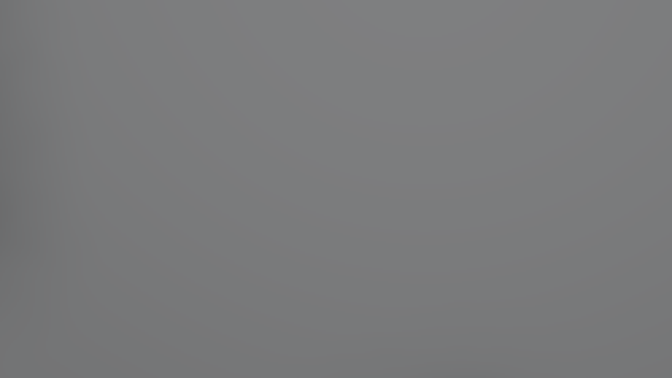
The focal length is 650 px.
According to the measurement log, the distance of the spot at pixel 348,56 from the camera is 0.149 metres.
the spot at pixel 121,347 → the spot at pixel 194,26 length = 0.093 metres
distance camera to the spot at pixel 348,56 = 0.149 metres
